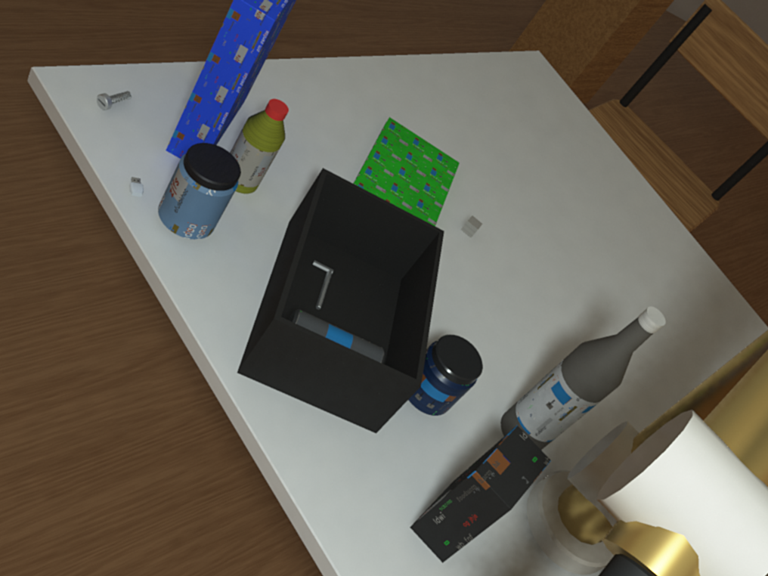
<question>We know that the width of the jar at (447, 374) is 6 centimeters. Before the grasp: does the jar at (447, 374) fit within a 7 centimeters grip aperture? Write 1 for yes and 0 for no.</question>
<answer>1</answer>
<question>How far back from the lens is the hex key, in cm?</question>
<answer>109 centimeters</answer>
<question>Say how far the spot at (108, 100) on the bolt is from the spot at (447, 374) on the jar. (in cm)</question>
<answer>52 centimeters</answer>
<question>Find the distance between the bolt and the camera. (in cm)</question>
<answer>108 centimeters</answer>
